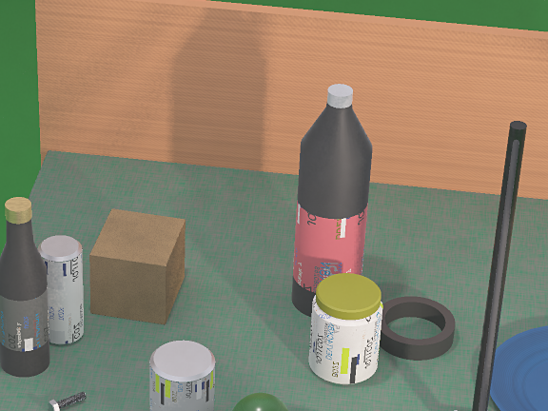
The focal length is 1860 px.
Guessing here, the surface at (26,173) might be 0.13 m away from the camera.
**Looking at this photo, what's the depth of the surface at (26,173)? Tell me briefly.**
In camera coordinates, the surface at (26,173) has a depth of 3.76 m.

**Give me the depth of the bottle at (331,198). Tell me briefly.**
The depth of the bottle at (331,198) is 2.25 m.

